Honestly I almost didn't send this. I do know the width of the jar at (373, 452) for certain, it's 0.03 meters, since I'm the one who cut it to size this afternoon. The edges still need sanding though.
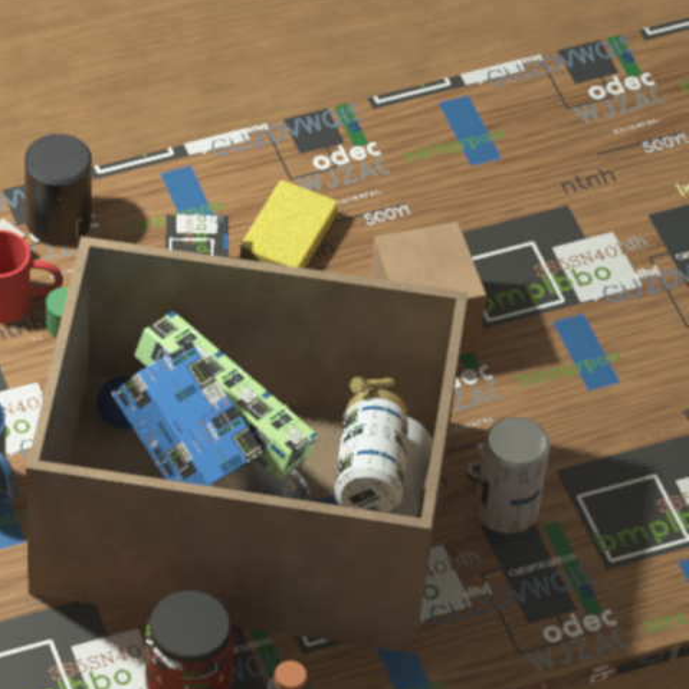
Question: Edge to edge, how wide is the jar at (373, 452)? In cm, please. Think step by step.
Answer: True size ~ 3.0 cm (from the question)
So the width is 3.0 cm.
